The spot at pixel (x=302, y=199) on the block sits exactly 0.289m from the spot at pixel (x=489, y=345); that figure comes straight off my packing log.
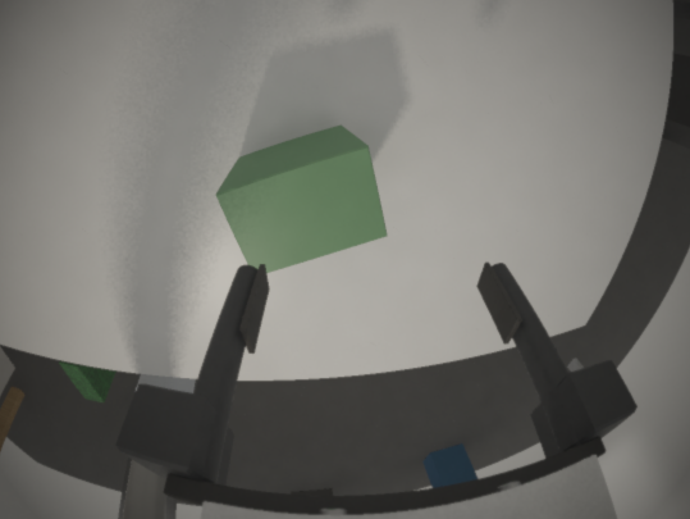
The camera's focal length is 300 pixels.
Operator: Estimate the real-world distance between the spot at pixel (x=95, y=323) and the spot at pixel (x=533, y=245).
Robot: It comes to 0.398m.
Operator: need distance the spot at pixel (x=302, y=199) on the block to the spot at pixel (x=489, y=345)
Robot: I get 0.289m.
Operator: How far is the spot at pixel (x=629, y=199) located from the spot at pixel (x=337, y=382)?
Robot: It comes to 1.04m.
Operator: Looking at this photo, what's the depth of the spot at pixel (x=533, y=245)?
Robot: 0.237m from the camera.
